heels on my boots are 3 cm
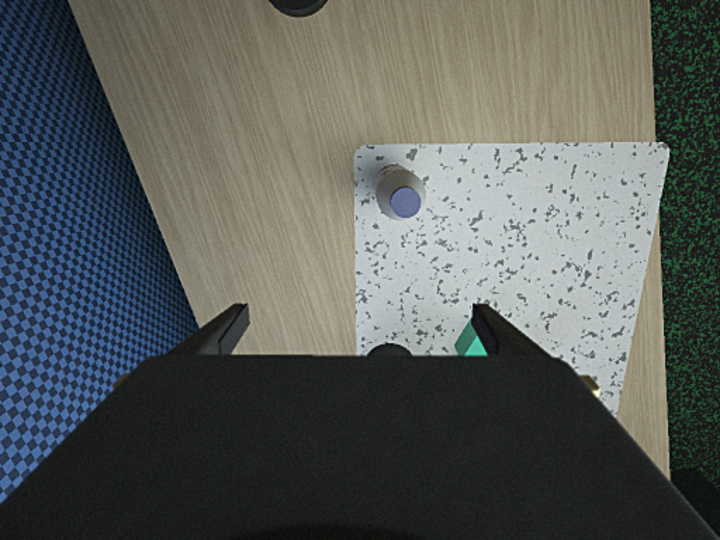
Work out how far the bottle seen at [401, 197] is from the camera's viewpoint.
41.3 cm

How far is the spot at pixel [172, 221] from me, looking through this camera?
59.5 cm

